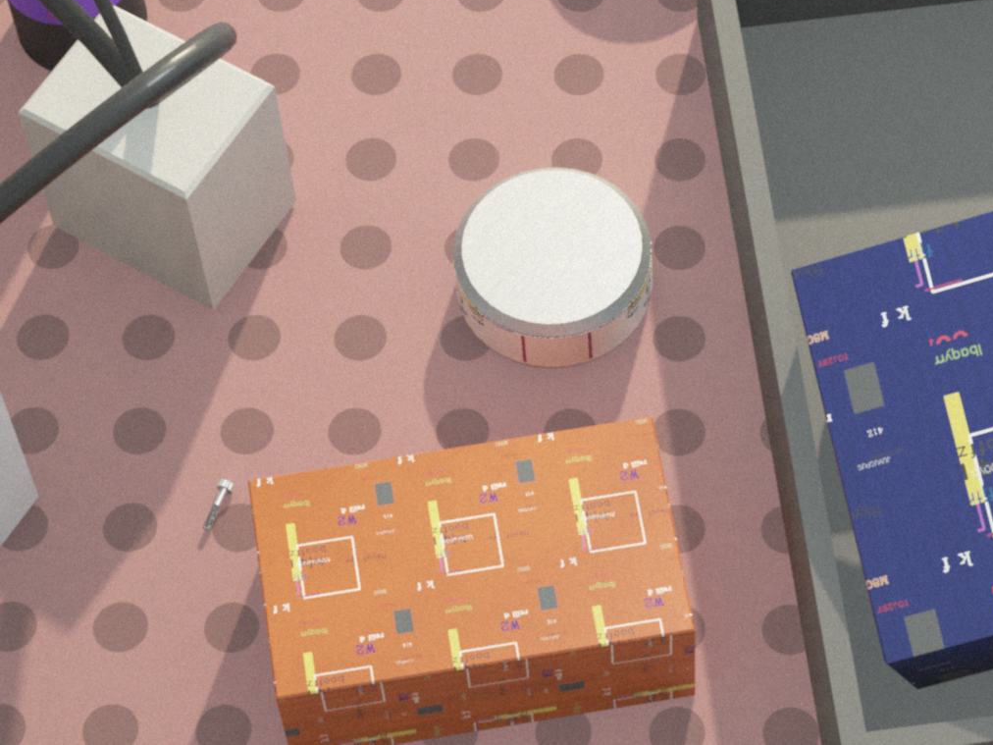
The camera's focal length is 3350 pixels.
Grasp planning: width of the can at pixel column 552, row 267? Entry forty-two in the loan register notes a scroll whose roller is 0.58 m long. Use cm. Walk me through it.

Depth ≈ 142.9 cm
Edges: (454, 267), (651, 267)
Apparent size = 651 − 454 = 197 px
Real size = depth × apparent size ÷ focal length = 142.9 × 197 ÷ 3350 = 8.4 cm
